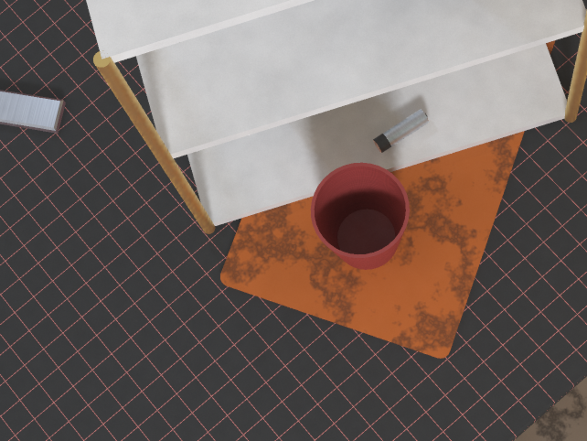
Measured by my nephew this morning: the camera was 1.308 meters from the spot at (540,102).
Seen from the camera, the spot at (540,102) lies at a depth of 1.308 meters.
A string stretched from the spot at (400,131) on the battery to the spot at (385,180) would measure 0.082 meters.
